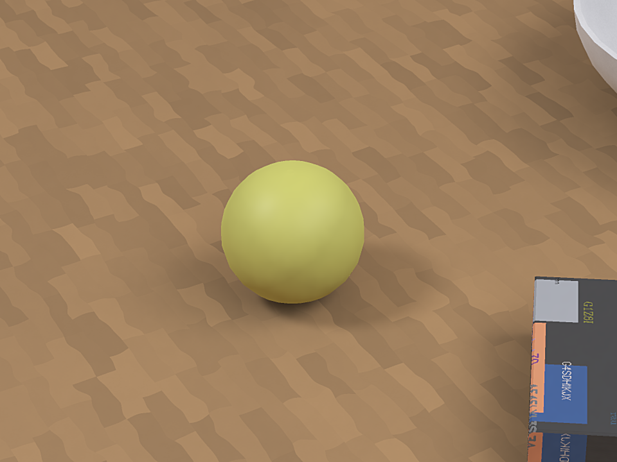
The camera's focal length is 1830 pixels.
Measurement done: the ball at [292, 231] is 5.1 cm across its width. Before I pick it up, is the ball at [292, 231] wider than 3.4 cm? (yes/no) Yes
